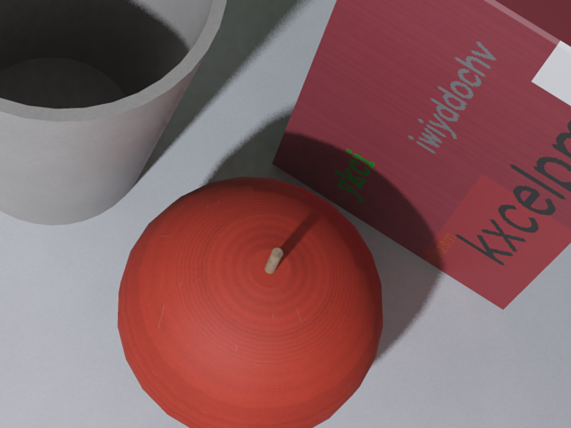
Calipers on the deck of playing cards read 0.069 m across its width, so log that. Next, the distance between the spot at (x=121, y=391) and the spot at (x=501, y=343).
0.105 m.
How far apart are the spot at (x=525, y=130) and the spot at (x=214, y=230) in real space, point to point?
0.074 m.
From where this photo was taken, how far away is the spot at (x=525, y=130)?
0.311 m.
